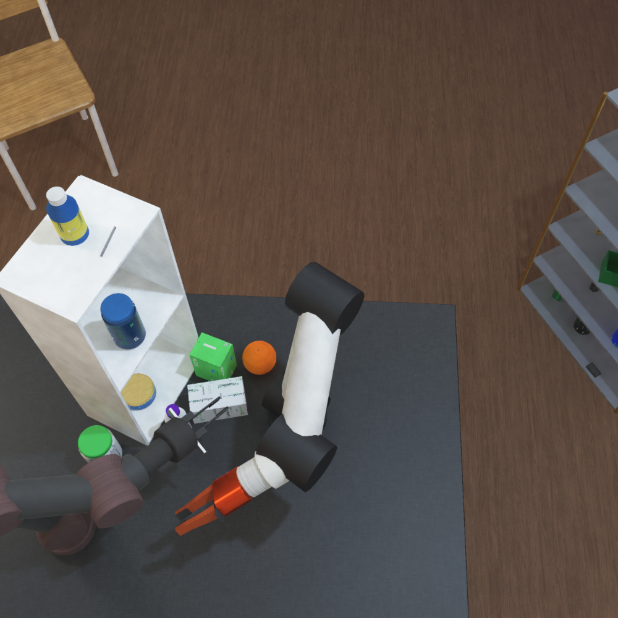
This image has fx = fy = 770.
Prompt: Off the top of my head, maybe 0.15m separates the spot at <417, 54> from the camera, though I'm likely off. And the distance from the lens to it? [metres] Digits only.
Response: 3.77

